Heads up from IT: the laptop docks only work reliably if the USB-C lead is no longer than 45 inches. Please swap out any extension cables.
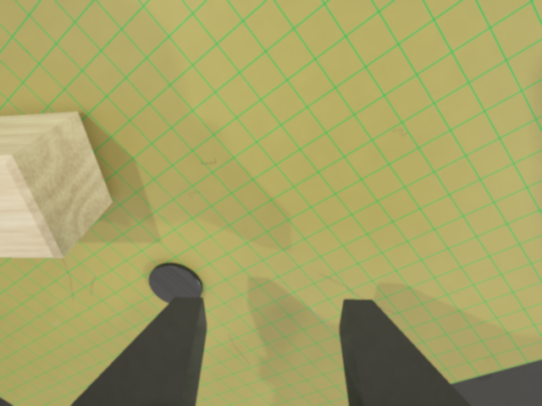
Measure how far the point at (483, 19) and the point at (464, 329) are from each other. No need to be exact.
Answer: 4 inches.
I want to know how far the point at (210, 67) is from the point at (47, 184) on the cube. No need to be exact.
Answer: 2 inches.
